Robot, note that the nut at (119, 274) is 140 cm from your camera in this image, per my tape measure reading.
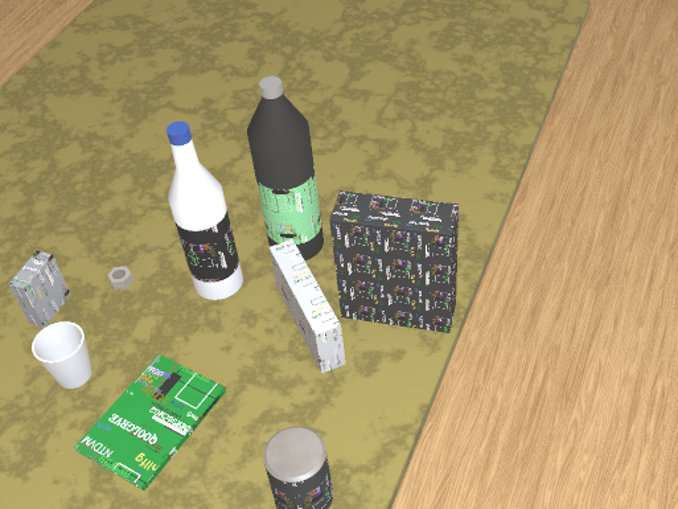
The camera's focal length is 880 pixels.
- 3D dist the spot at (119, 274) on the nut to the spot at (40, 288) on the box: 13 cm
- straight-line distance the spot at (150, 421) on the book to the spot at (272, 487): 23.8 cm
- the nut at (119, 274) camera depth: 140 cm
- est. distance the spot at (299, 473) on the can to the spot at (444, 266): 34.1 cm
